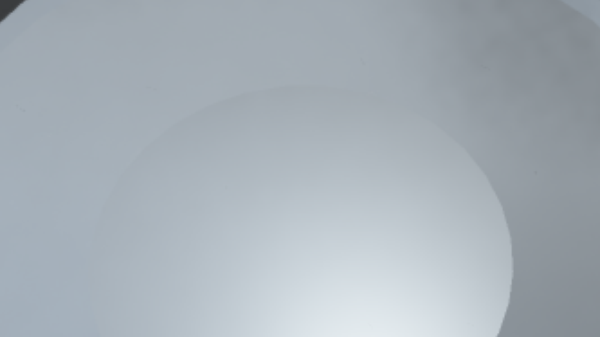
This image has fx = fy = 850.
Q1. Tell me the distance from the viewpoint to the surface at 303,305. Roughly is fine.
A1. 0.16 m

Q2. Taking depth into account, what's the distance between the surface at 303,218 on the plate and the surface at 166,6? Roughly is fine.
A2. 0.05 m

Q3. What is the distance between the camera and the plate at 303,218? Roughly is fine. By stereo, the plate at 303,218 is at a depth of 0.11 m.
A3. 0.11 m

